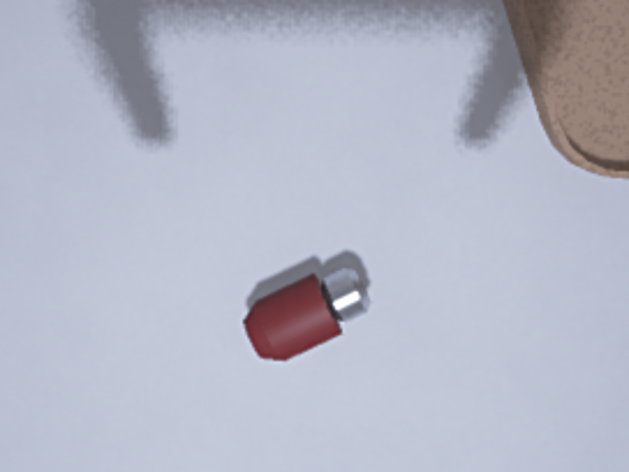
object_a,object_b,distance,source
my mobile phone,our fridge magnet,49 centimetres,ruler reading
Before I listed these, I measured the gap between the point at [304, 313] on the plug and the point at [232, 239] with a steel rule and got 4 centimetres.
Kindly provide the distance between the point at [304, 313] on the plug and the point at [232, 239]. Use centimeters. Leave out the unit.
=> 4
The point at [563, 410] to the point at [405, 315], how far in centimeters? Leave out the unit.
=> 7.5
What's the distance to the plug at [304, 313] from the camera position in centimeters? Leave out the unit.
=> 25
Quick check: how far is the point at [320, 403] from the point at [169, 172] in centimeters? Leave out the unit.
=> 10.3
